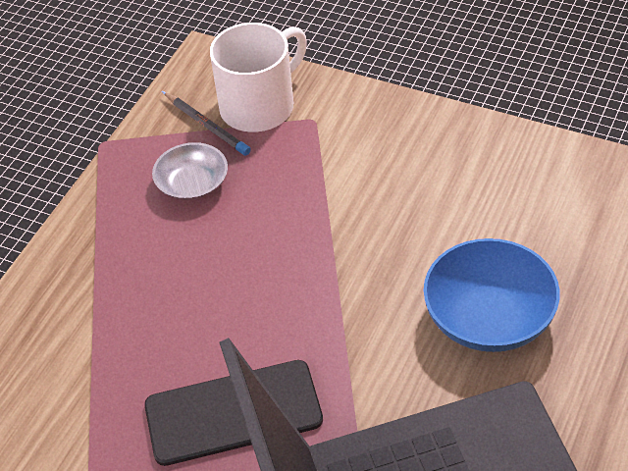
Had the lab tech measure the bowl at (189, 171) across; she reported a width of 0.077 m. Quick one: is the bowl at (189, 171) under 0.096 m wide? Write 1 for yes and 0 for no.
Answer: 1
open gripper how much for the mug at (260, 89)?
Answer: 0.084 m
